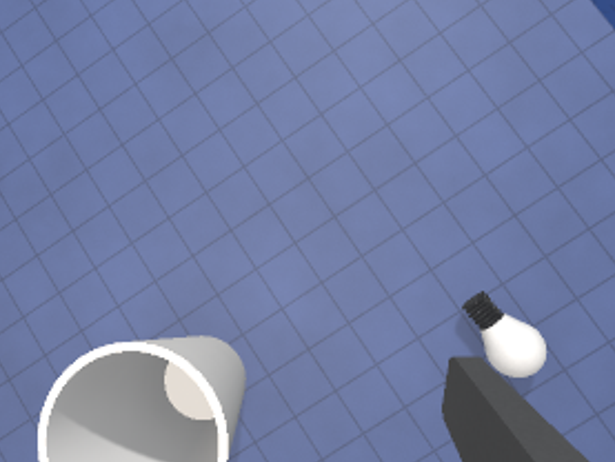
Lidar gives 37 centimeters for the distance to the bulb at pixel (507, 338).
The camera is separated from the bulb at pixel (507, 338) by 37 centimeters.
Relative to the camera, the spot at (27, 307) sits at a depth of 41.3 centimeters.
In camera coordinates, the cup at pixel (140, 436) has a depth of 33.6 centimeters.
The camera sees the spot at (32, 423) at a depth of 40.5 centimeters.
